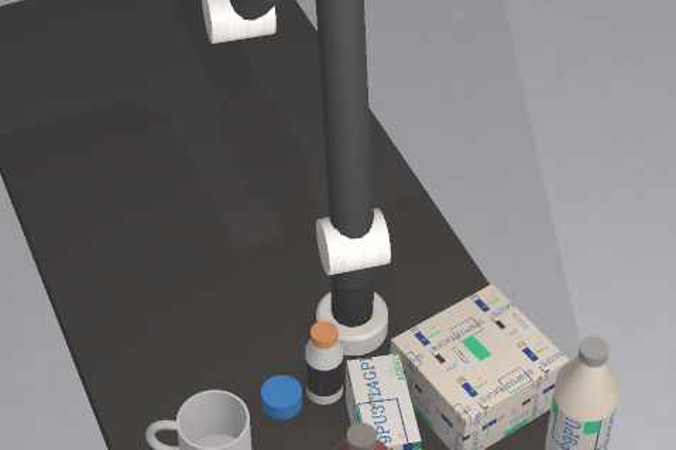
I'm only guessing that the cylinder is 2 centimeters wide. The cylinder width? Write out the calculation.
Distance: about 169.4 cm
Edges: (261, 397), (301, 397)
Size in pixels = 301 - 261 = 40 px
Focal length: about 1490 px
Physical size = distance * size in pixels / focal length = 169.4 * 40 / 1490 = 4.5 cm
